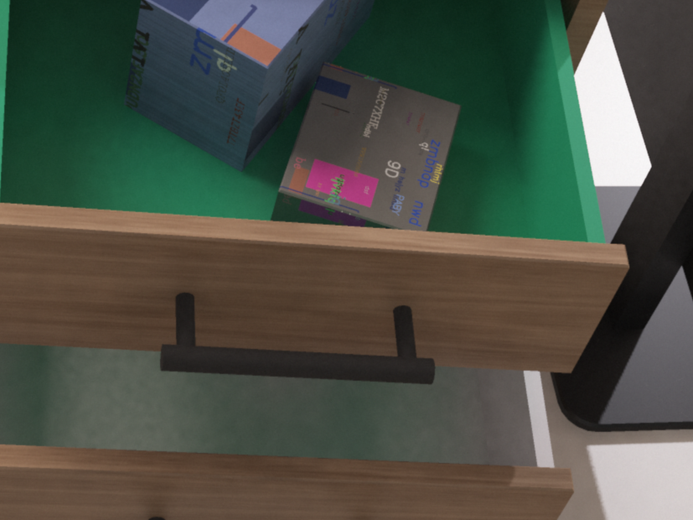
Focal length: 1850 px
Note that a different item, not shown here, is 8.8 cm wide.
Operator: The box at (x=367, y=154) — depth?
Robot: 85.4 cm
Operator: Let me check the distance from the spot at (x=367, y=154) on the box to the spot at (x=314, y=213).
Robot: 4 cm
